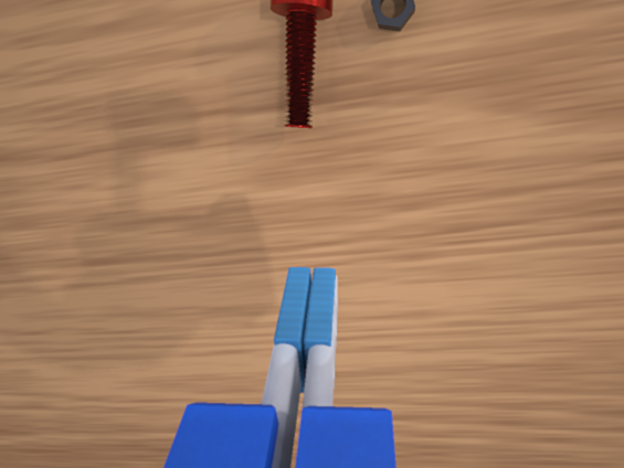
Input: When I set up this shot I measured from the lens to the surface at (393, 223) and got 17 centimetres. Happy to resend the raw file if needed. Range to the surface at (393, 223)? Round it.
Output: 17 centimetres
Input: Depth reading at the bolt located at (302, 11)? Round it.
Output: 14 centimetres
